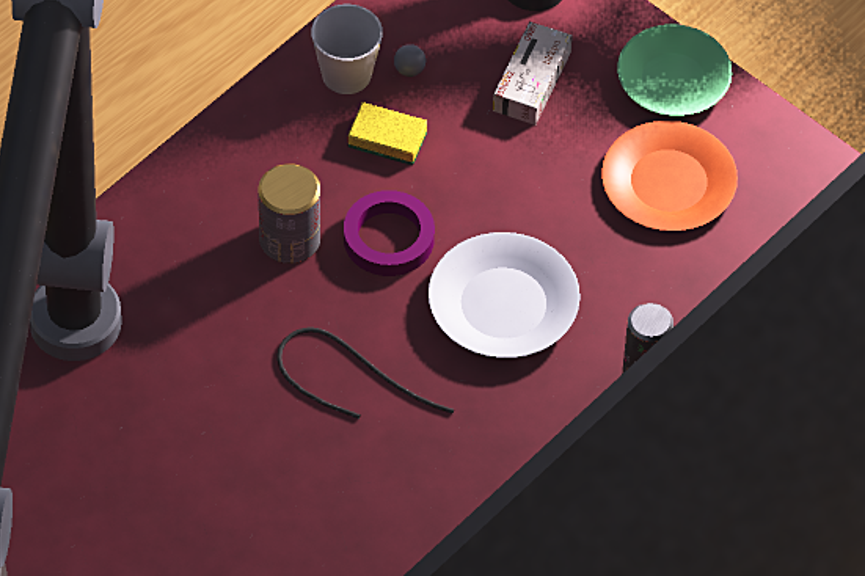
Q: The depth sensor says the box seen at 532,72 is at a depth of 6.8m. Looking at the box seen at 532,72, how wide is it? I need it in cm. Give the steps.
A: Depth ≈ 680.0 cm (from the question)
Opposite edges: (511, 62), (554, 83)
Span in pixels = sqrt((554 - 511)^2 + (83 - 62)^2) = 48 px
Focal length ≈ 4320 px
Actual span = depth * span in pixels / focal length = 680.0 * 48 / 4320 = 7.6 cm
